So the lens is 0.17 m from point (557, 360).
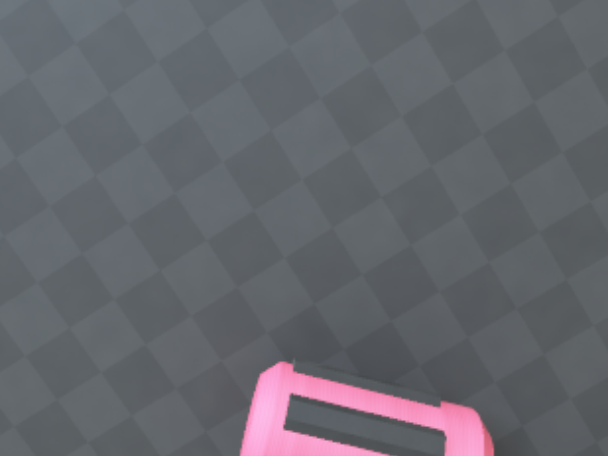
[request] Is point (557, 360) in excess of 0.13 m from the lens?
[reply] yes
